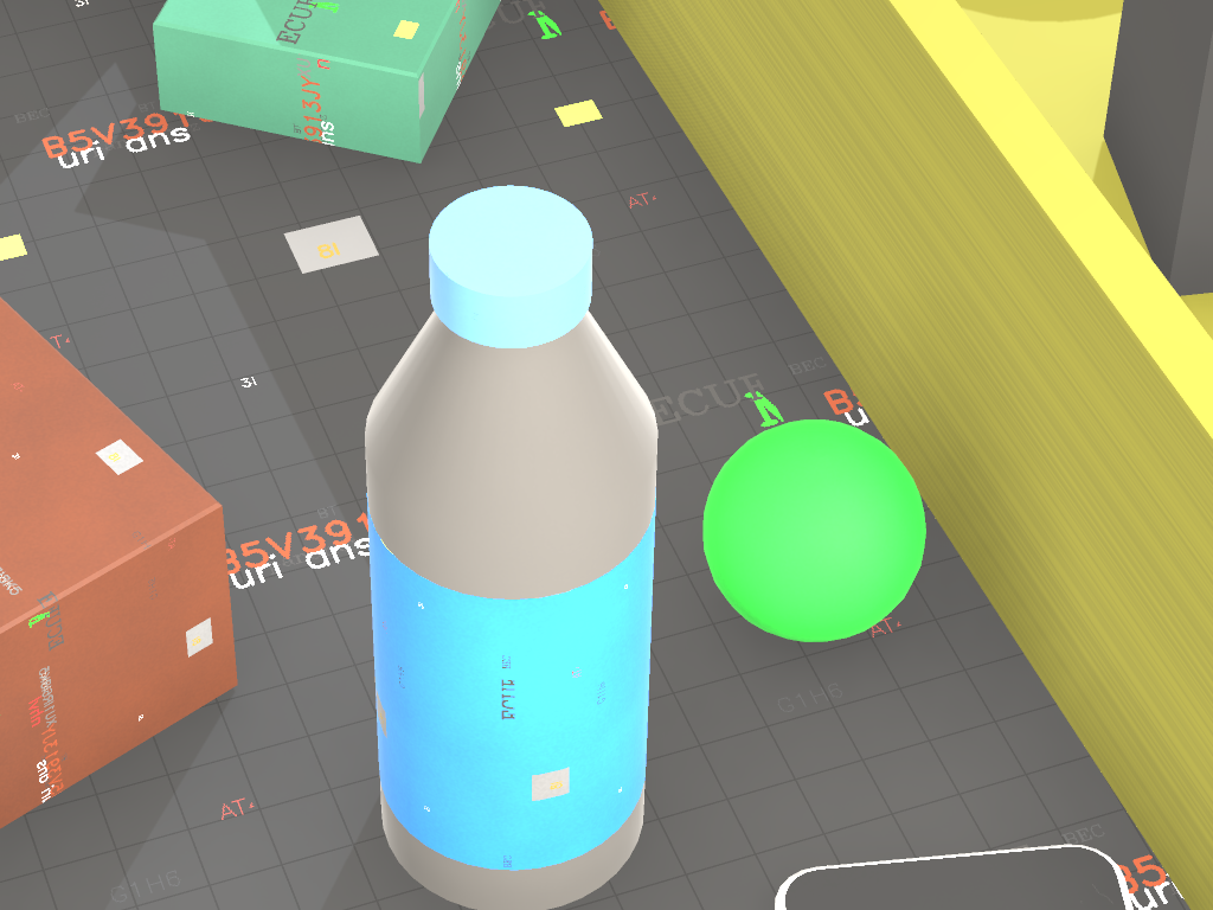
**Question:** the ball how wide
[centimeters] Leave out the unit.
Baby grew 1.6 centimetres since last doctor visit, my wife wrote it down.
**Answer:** 4.9

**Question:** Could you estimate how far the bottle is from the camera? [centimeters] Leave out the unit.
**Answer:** 69.7

